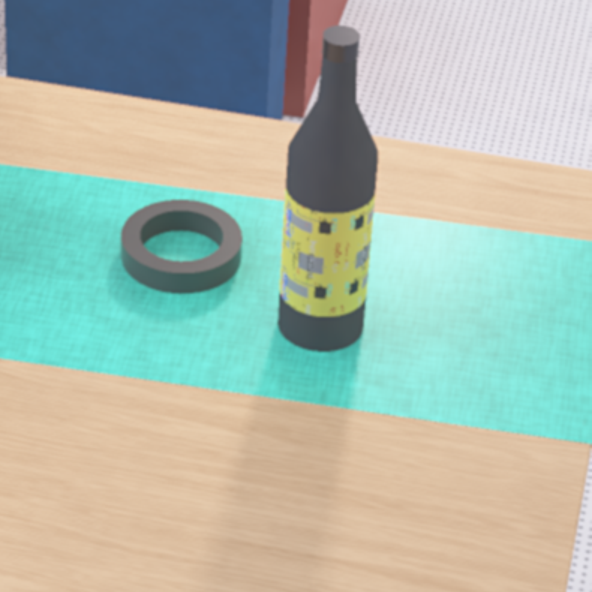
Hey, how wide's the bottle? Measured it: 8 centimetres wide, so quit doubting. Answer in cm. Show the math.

True size = 8.0 cm, as given
Answer: 8.0 cm
